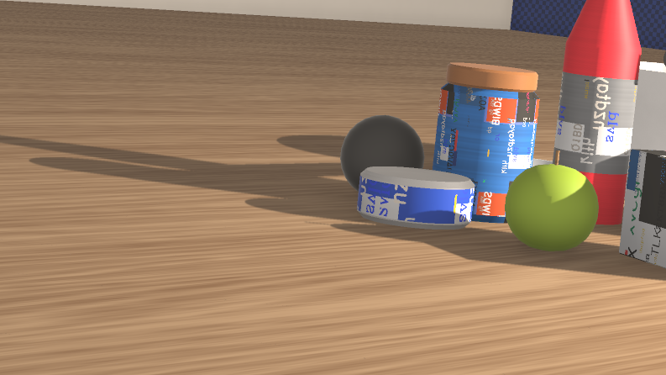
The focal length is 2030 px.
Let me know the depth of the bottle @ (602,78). 1.58 meters
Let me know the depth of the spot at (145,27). 3.83 meters
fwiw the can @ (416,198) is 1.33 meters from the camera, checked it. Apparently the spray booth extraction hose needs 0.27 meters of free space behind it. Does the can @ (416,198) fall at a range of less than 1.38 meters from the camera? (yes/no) yes
